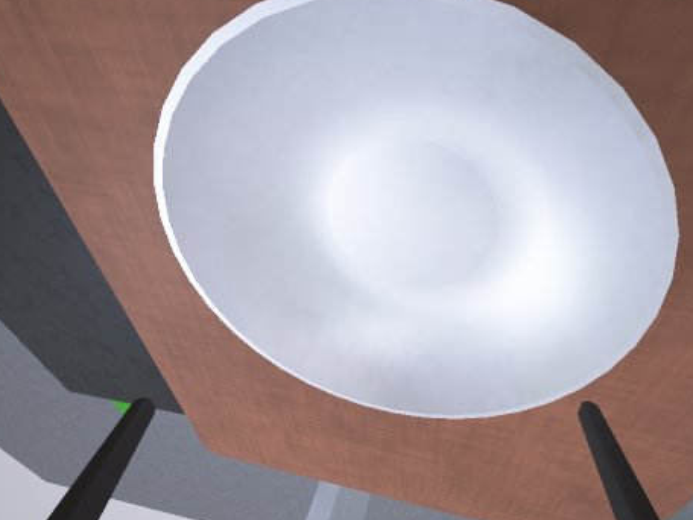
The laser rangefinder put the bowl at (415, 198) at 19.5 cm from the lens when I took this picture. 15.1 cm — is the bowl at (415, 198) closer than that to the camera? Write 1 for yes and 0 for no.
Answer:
0
